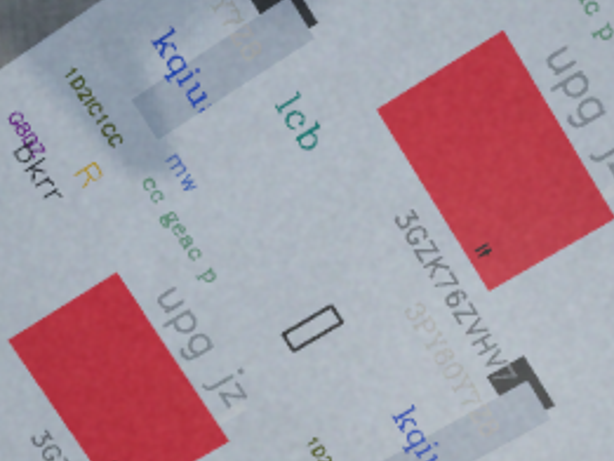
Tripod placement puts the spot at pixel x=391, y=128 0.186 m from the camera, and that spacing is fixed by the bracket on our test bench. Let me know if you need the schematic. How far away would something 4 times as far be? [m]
0.744 m.
